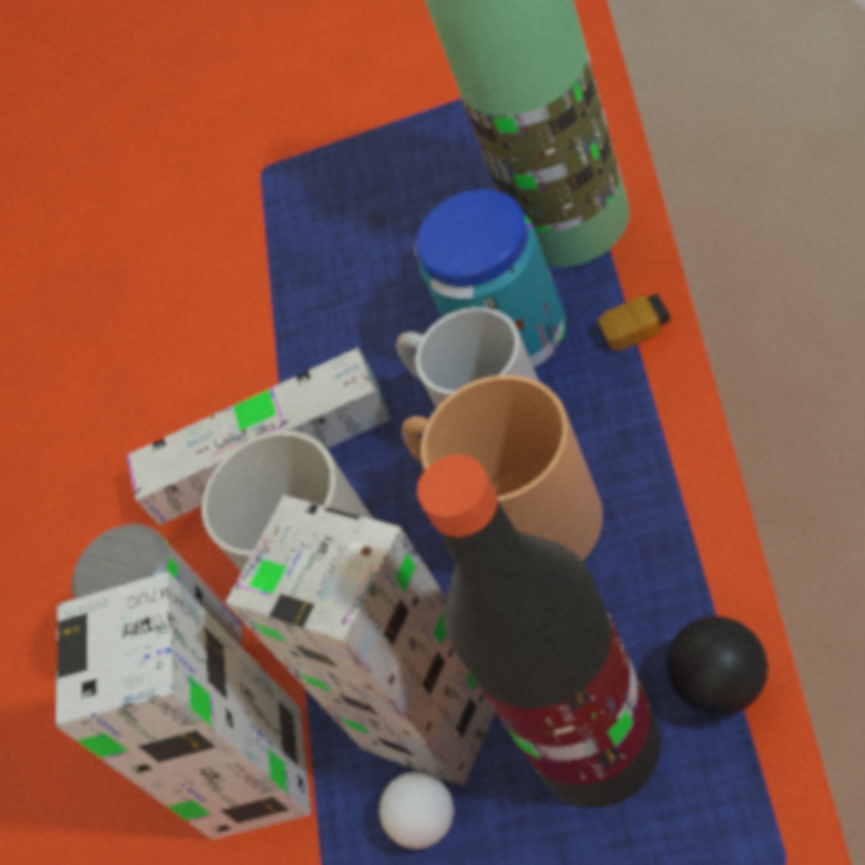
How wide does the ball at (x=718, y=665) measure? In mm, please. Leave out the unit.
55
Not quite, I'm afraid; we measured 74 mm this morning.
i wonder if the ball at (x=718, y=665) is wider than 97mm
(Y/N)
N
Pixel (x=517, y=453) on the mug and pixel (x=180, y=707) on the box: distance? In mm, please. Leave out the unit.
419
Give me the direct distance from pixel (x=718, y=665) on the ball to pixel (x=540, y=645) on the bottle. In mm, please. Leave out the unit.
225
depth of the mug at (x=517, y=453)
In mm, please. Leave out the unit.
1230
